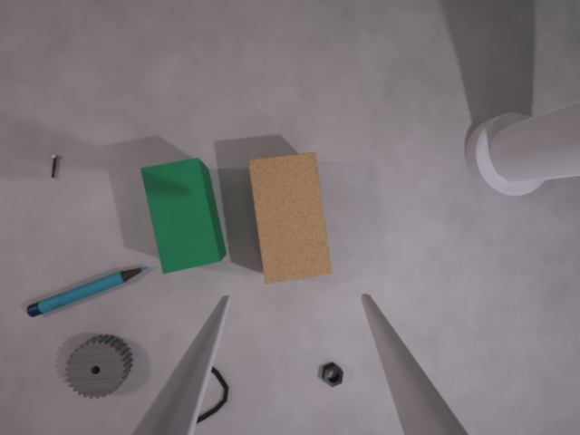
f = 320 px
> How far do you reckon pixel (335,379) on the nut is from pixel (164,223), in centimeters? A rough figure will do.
23 centimeters
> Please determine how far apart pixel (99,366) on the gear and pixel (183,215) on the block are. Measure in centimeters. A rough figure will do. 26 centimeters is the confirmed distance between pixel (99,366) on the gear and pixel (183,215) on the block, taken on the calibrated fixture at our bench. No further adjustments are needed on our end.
I'll go with the given 26 centimeters.
